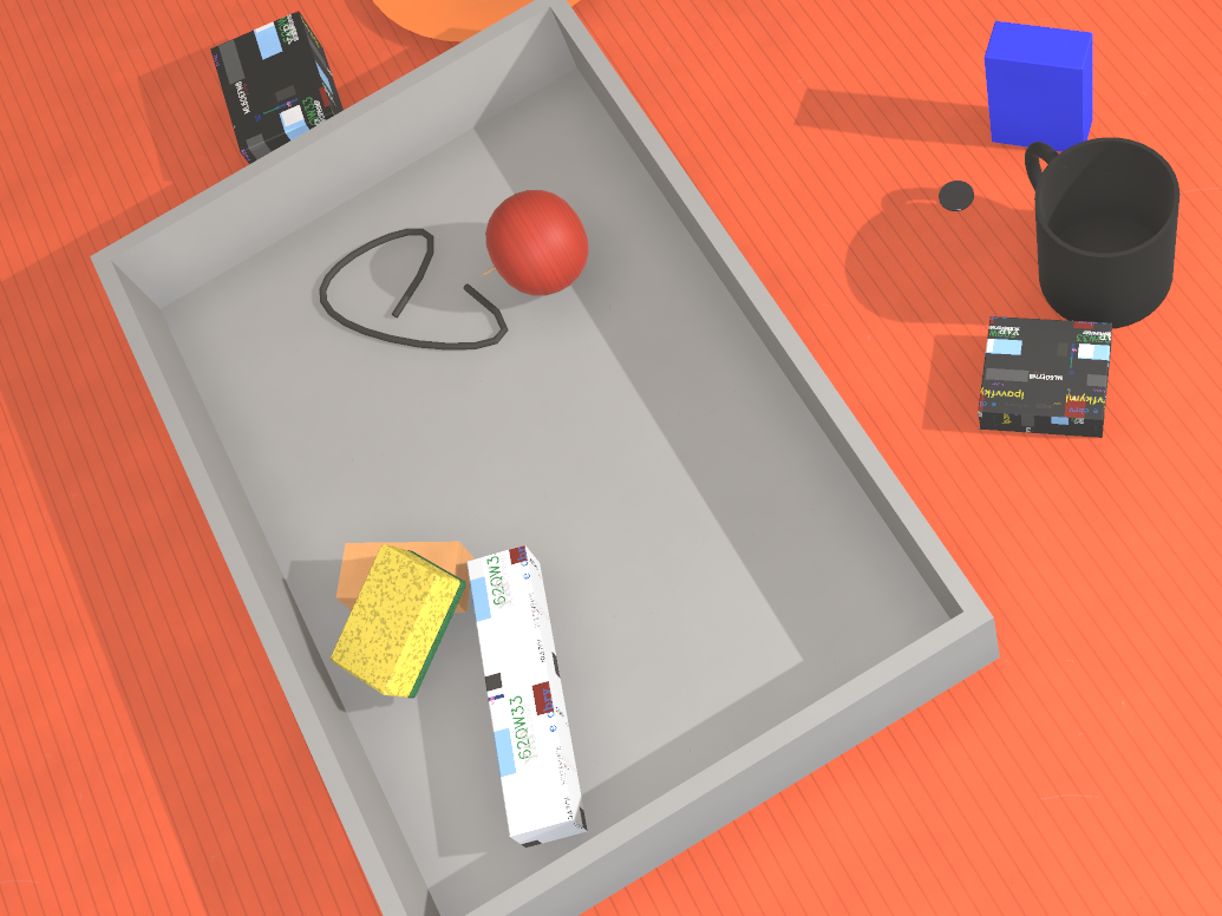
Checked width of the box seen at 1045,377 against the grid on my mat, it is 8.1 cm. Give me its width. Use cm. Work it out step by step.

Real size ≈ 8.1 cm (given)
No estimate is needed, so the answer is 8.1 cm.
